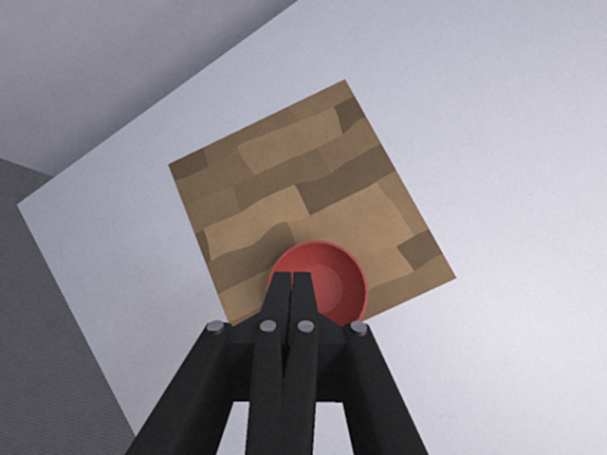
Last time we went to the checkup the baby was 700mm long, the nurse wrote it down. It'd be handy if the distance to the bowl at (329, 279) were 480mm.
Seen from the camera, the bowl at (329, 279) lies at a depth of 369mm.
